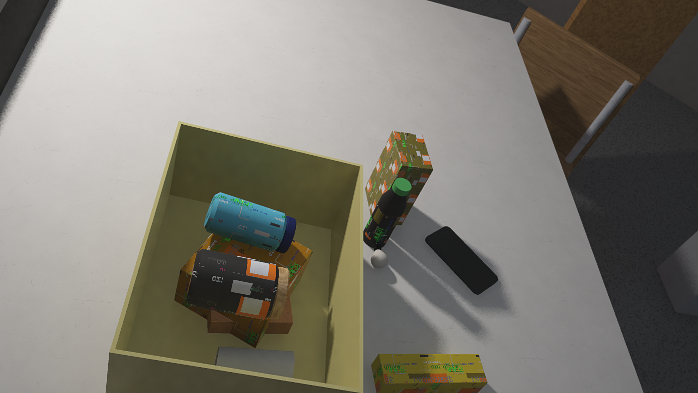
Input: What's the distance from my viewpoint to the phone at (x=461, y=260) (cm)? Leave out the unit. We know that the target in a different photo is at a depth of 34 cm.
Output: 122.1
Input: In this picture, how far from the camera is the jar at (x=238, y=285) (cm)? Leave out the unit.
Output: 85.6
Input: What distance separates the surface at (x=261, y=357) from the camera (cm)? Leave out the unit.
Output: 89.6
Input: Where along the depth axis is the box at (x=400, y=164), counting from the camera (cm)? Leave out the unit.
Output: 112.3
